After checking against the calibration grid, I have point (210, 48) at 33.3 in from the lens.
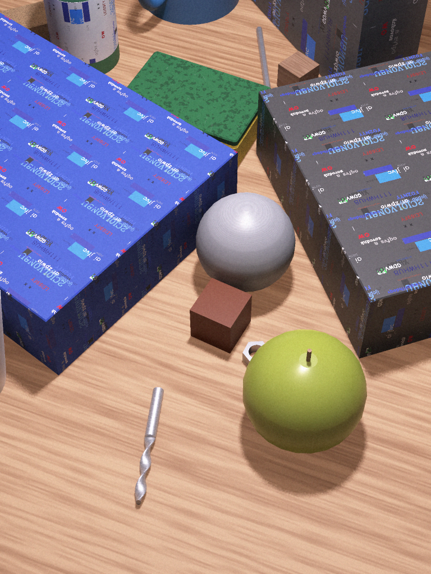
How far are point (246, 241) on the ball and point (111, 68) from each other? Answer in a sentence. I get 10.3 in.
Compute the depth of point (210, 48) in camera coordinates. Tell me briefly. 33.3 in, as you mentioned.
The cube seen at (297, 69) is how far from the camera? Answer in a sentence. The camera is 31.3 in from the cube seen at (297, 69).
